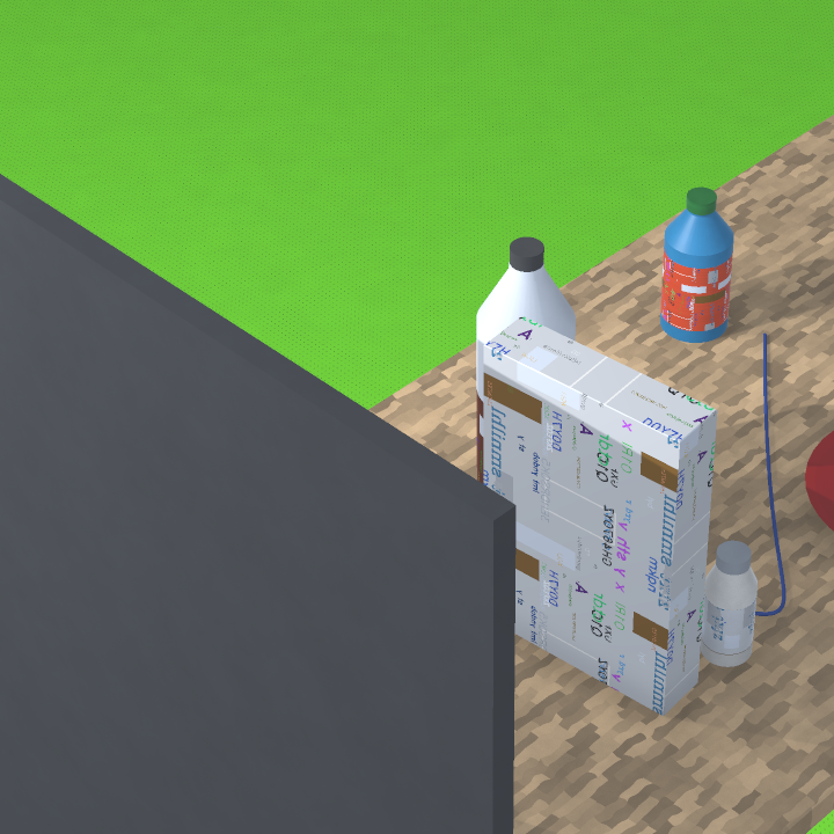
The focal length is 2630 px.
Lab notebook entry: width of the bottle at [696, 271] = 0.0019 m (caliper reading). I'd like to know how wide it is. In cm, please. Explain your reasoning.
0.0019 m can't be right, so I'll go by the picture.
Depth ≈ 262.7 cm
Edge pixels: (662, 262), (730, 267)
Size in pixels = √((730 - 662)² + (267 - 262)²) = 68 px
True size = depth × size in pixels / focal length = 262.7 × 68 / 2630 = 6.8 cm
